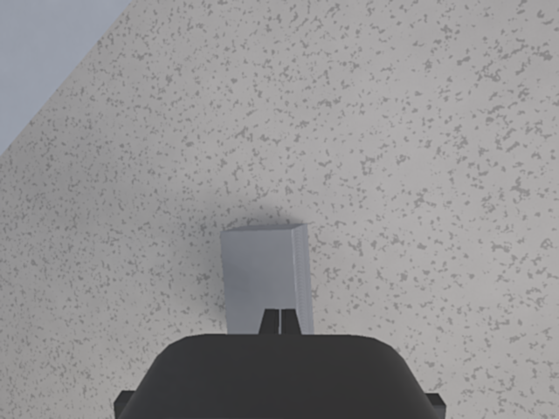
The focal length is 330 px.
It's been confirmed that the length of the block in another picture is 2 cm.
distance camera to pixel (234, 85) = 20.5 cm.
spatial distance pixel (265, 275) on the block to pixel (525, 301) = 12.9 cm.
